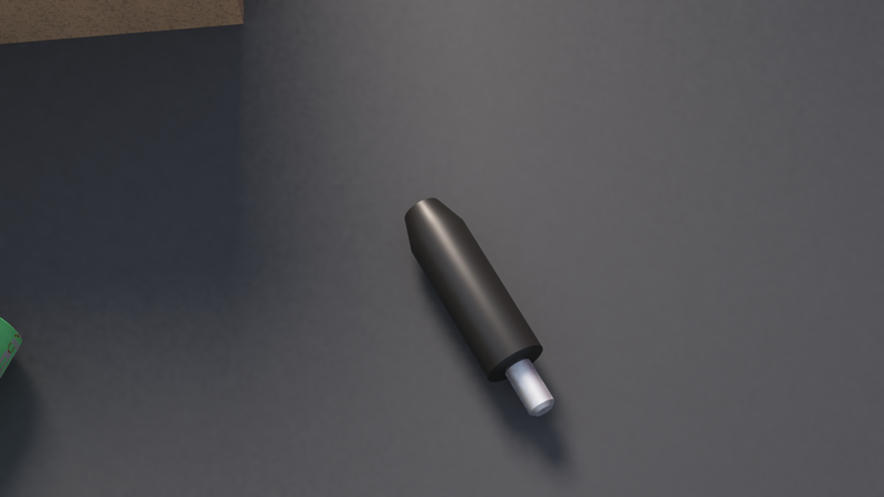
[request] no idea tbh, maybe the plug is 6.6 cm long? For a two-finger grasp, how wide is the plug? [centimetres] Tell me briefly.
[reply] The width of the plug is 1.2 cm.
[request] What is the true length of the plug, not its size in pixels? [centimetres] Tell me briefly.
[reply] The true length of the plug, not its pixel size, is 5 cm.
